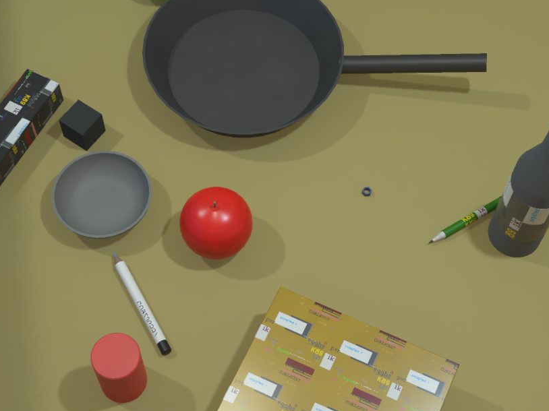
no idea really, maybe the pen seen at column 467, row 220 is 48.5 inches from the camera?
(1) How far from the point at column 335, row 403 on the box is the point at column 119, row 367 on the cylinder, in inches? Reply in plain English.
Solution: Between the point at column 119, row 367 on the cylinder and the point at column 335, row 403 on the box, the distance is 8.4 inches.
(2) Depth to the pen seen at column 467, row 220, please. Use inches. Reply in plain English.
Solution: The range from the camera to the pen seen at column 467, row 220 is 45.6 inches.
